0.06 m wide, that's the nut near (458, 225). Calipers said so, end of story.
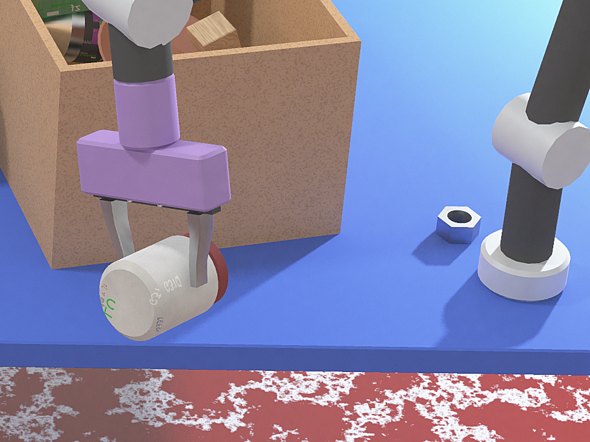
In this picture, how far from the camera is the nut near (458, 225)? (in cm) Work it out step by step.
Physical size = 6.0 cm, as given
Opposite edges: (436, 222), (479, 228)
Size in pixels = sqrt((479 - 436)^2 + (228 - 222)^2) = 43 px
Focal length ≈ 2730 px
Depth = focal length * physical size / size in pixels = 2730 * 6.0 / 43 = 380.9 cm
